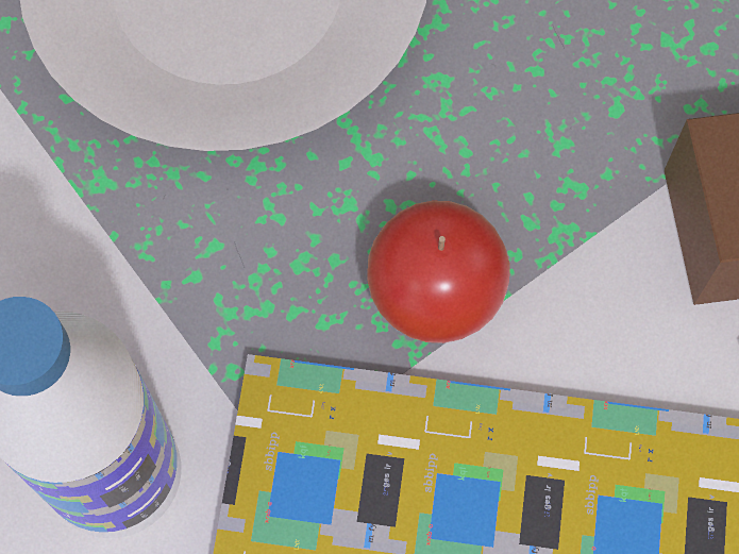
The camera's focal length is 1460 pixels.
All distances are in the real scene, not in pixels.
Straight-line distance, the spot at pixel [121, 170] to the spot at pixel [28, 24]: 8.4 cm.
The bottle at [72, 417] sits 49.6 cm from the camera.
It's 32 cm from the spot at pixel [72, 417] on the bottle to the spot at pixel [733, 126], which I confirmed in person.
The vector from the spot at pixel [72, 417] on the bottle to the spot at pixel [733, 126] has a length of 32 cm.
